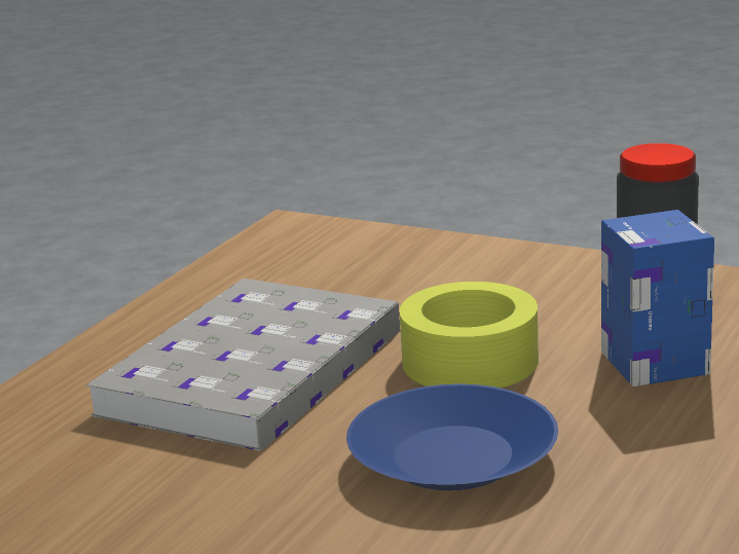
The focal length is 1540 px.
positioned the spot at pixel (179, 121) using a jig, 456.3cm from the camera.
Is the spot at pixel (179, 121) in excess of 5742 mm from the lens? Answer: no
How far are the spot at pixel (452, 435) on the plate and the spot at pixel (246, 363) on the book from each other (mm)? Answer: 186 mm
